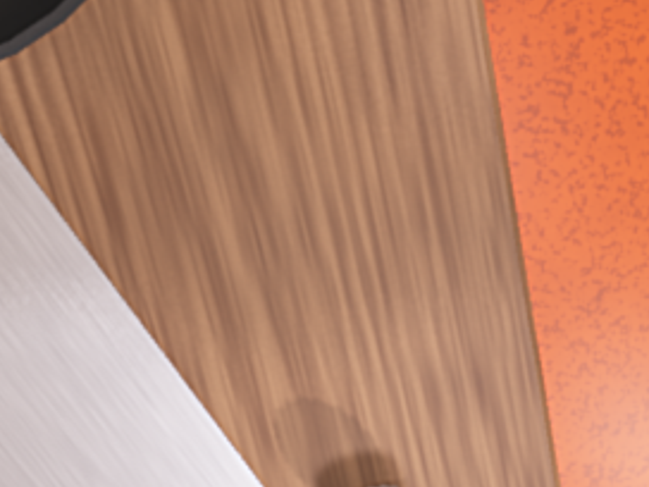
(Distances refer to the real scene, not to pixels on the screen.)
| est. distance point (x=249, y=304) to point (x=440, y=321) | 5.2 centimetres. |
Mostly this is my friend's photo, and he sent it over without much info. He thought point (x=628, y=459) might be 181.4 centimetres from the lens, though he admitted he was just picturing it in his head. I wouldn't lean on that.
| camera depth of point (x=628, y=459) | 121.1 centimetres. |
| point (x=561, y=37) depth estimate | 109.1 centimetres. |
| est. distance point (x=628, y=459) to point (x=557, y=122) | 40 centimetres. |
